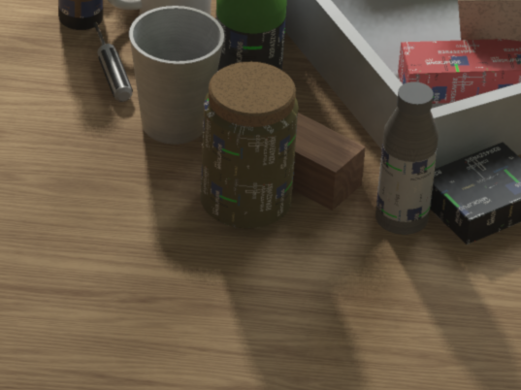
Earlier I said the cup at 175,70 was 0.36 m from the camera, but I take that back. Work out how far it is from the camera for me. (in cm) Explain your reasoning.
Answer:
True size ≈ 7.3 cm
Edges: (136, 80), (217, 69)
Apparent size = √((217 − 136)² + (80 − 69)²) = 82 px
Focal length ≈ 2510 px
Depth = focal length × true size / apparent size = 2510 × 7.3 / 82 = 223.5 cm
